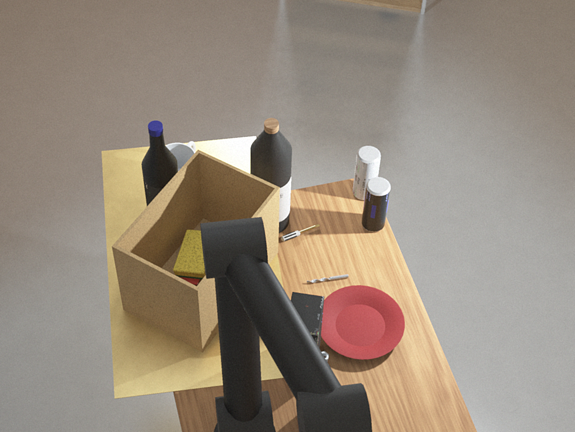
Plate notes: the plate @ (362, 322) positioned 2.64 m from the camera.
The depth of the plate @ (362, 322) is 2.64 m.
